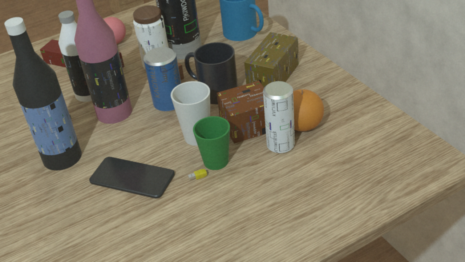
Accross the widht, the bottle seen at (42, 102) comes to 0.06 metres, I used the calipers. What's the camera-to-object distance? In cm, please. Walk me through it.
Actual size ≈ 6.0 cm (your figure)
Edges: (19, 101), (59, 85)
Size in pixels = √((59 - 19)² + (101 - 85)²) = 43 px
Focal length ≈ 610 px
Distance = focal length · actual size / size in pixels = 610 · 6.0 / 43 = 85.1 cm
